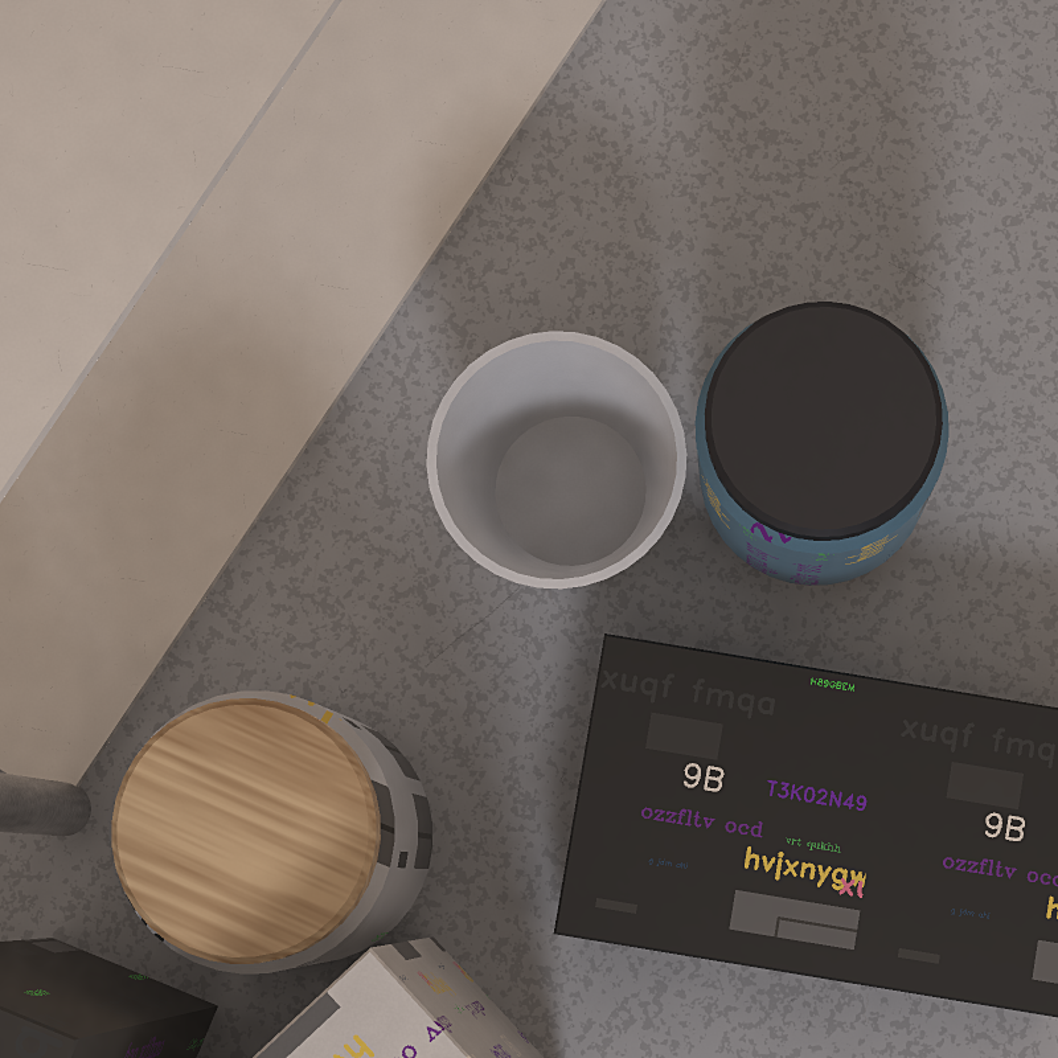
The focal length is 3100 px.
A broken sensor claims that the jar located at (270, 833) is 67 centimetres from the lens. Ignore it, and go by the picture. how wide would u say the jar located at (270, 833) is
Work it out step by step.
Depth ~ 89.9 cm
Edge pixels: (244, 691), (297, 967)
Size in the image = sqrt((297 - 244)**2 + (967 - 691)**2) = 281 px
True size = depth * size in the image / focal length = 89.9 * 281 / 3100 = 8.1 cm
